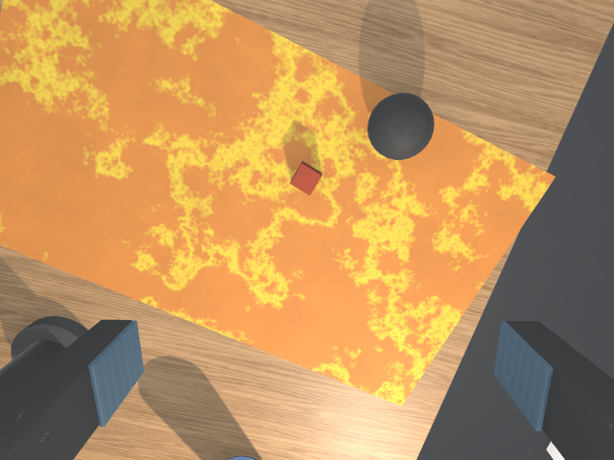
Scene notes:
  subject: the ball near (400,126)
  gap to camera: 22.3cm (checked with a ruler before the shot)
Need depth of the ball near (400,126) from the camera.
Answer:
In camera coordinates, the ball near (400,126) has a depth of 22.3cm.
